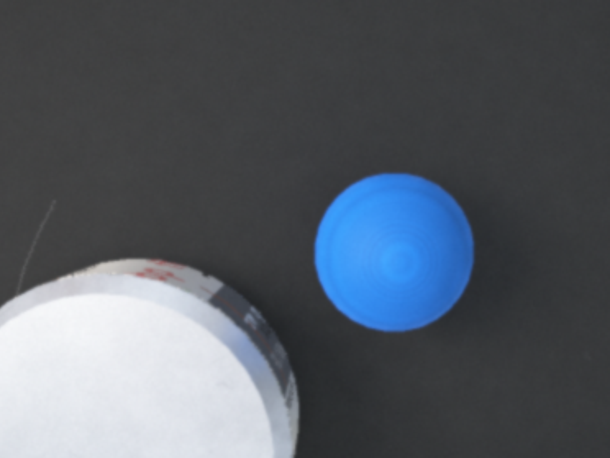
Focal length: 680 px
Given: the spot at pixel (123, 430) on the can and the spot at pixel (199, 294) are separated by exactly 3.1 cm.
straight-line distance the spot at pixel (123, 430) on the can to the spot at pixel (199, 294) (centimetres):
3.1
